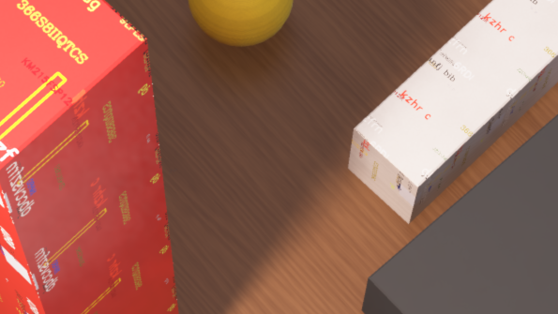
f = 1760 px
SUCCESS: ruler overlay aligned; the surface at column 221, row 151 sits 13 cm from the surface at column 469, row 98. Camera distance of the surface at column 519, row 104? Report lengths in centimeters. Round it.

That's 87 cm.

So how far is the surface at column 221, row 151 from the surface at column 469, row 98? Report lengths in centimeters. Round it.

It comes to 13 cm.

